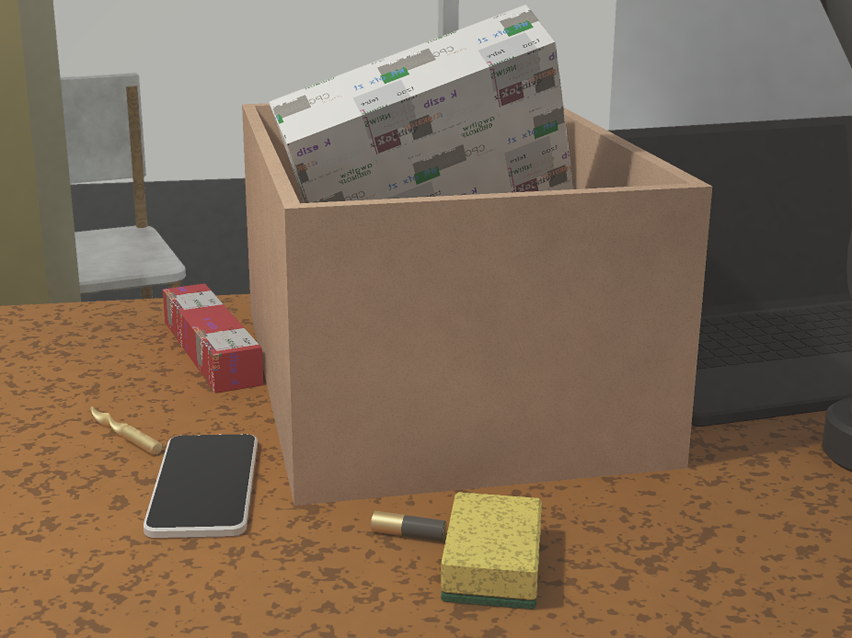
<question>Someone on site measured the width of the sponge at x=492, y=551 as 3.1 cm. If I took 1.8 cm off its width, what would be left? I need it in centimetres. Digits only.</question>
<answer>1.3</answer>
